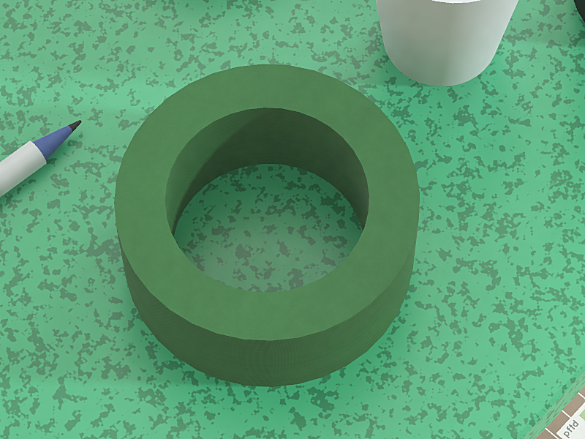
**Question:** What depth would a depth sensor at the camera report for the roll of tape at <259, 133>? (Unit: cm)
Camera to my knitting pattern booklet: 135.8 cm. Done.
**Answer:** 82.9 cm

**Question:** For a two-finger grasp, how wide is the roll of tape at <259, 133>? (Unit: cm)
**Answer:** 11.2 cm

